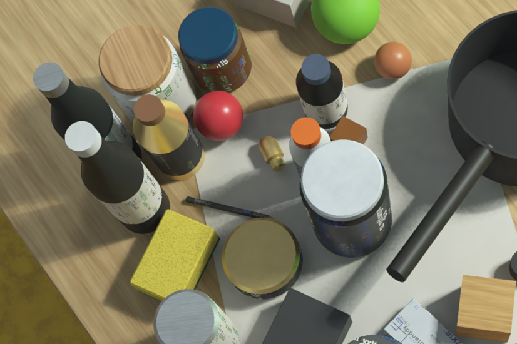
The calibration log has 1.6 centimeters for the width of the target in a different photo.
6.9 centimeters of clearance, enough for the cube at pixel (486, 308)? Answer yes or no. yes
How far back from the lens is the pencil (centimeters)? 118.3
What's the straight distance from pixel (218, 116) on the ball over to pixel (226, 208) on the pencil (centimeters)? 10.4
